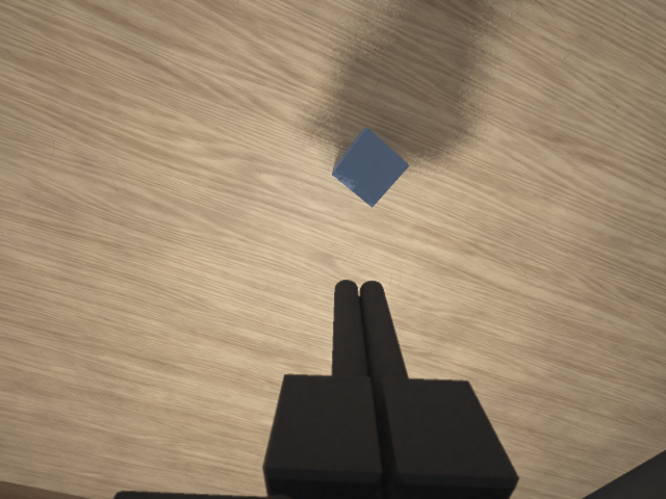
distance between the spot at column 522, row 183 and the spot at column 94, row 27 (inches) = 12
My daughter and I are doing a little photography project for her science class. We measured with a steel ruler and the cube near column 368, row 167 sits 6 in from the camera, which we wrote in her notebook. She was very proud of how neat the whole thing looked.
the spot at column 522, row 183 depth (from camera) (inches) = 7
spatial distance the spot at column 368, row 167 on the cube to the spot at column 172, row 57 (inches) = 6
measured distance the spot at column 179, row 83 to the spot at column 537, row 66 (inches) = 9
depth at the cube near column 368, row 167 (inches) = 6
